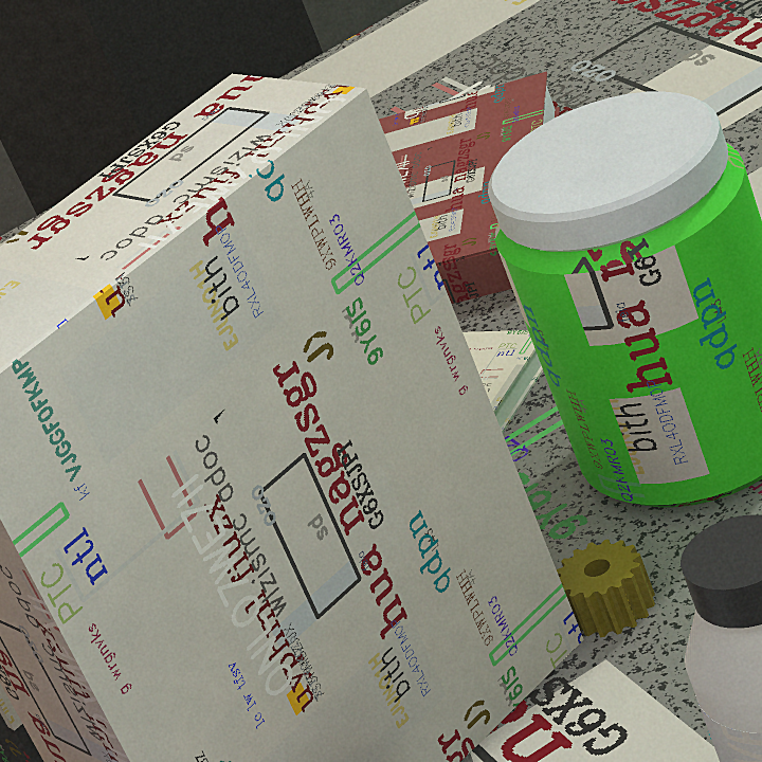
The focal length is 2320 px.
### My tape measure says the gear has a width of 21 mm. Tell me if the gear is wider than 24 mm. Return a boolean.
False

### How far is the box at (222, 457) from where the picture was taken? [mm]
515

